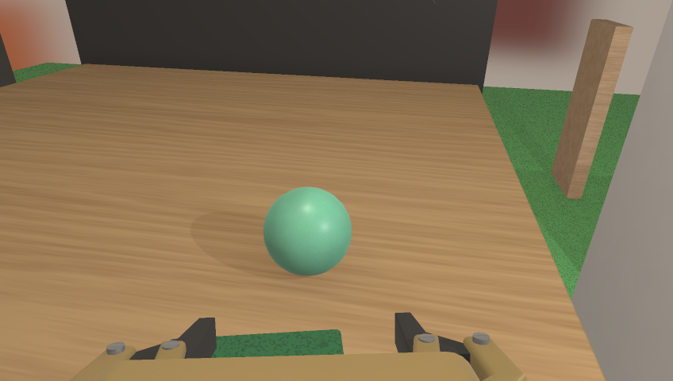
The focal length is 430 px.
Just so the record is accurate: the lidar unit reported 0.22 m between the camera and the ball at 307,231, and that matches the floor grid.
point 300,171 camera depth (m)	0.376
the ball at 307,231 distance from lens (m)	0.22
